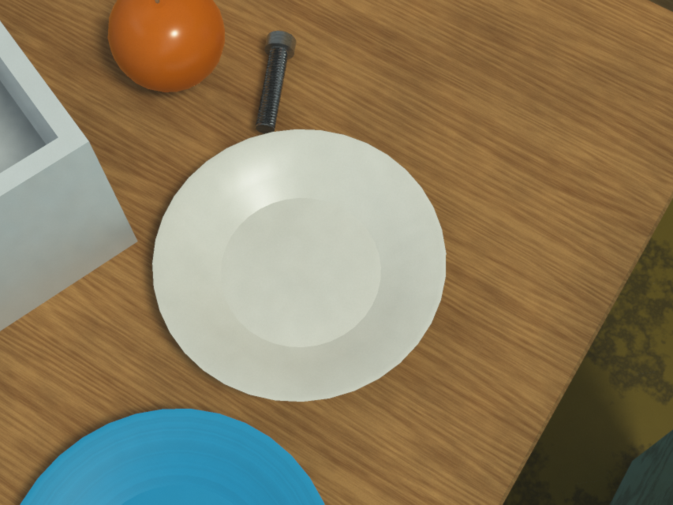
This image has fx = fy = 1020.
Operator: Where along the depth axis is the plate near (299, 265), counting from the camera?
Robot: approx. 58.3 cm
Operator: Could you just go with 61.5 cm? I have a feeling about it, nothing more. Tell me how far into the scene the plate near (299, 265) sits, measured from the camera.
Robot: approx. 58.3 cm
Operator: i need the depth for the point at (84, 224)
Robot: approx. 54.1 cm
